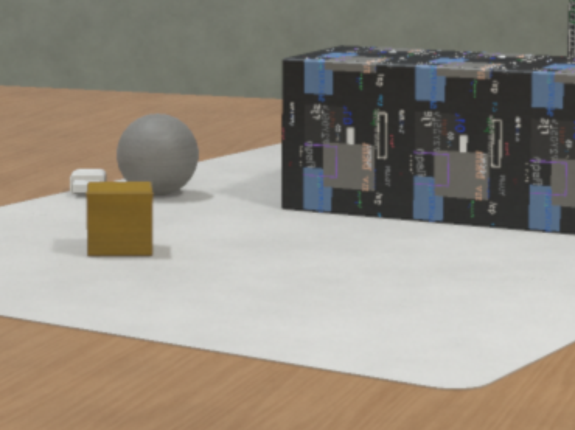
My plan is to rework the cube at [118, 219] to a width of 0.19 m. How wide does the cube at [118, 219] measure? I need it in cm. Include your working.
Depth ≈ 83.0 cm
Endpoints: (87, 219), (151, 219)
Size in the image = 151 - 87 = 64 px
Focal length ≈ 2020 px
True size = depth * size in the image / focal length = 83.0 * 64 / 2020 = 2.6 cm
